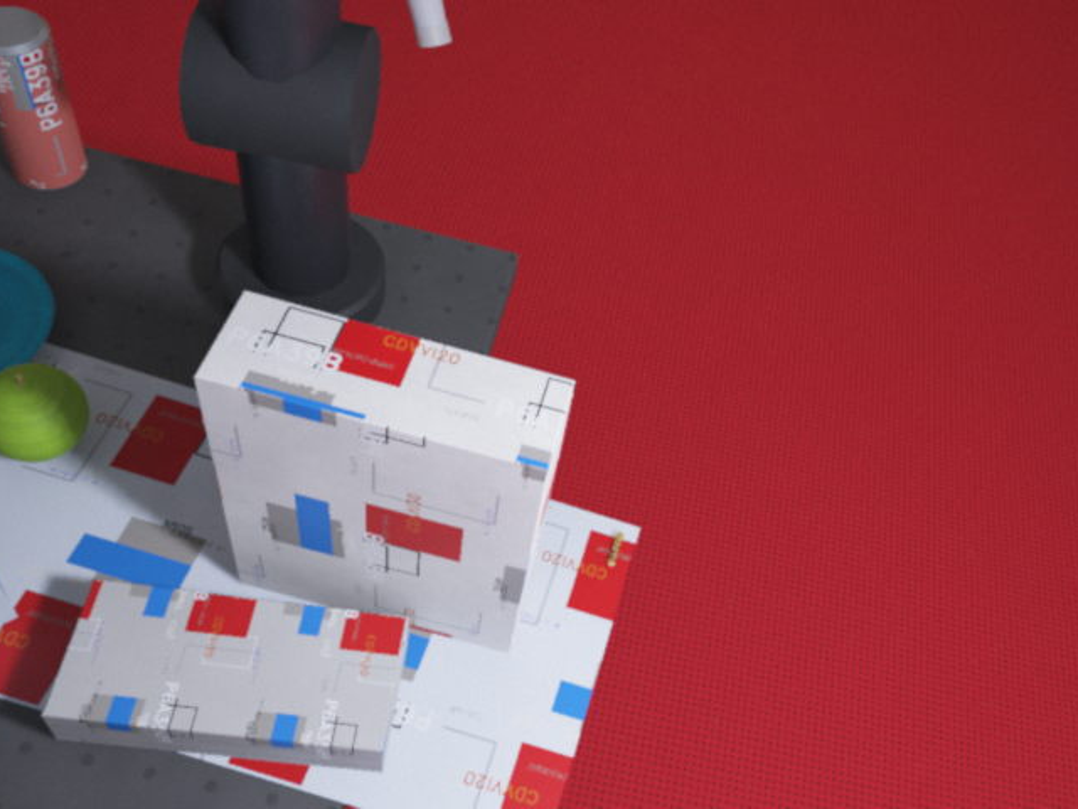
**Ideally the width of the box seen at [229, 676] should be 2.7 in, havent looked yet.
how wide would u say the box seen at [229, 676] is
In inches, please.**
3.5 in

